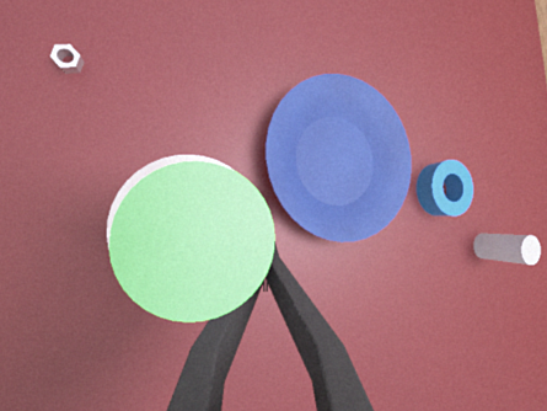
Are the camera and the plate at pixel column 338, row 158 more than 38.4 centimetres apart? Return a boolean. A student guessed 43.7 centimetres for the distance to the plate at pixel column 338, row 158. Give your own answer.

False.

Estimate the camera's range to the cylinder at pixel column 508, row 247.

28.7 centimetres.

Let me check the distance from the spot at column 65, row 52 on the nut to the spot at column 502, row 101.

49.4 centimetres.

